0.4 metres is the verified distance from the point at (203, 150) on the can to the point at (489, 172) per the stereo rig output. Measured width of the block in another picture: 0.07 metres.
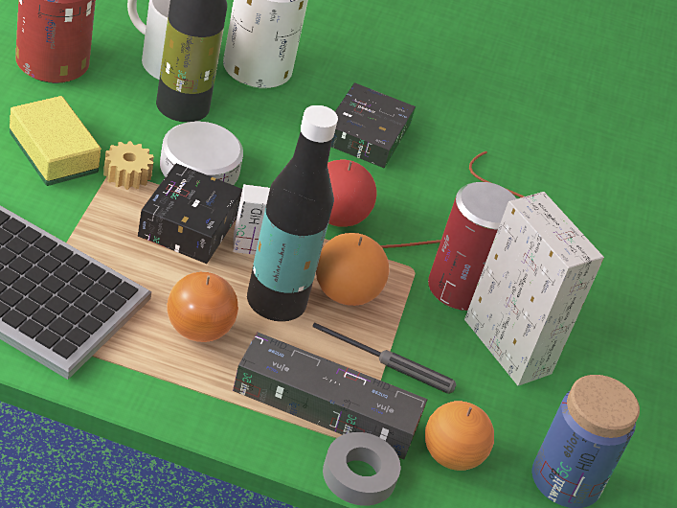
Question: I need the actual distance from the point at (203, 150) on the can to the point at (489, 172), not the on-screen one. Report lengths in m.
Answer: 0.4 metres

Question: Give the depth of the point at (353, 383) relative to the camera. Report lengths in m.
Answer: 1.57 metres.

